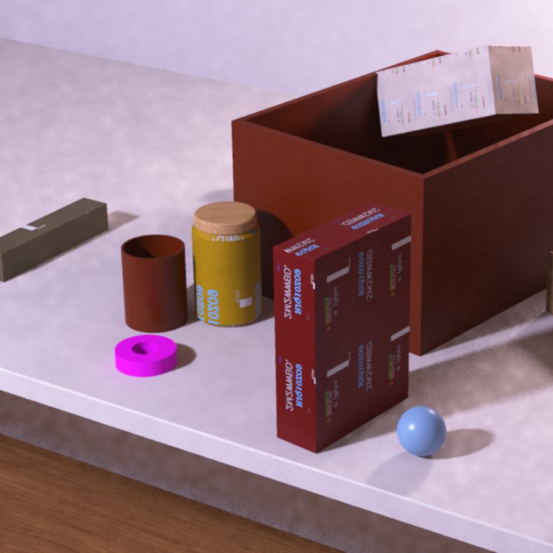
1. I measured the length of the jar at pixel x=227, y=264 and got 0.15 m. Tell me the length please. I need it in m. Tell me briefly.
Based on your figure, 0.15 m.
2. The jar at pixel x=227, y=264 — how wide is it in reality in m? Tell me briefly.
0.08 m wide.
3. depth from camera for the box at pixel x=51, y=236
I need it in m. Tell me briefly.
Depth: 2.19 m.
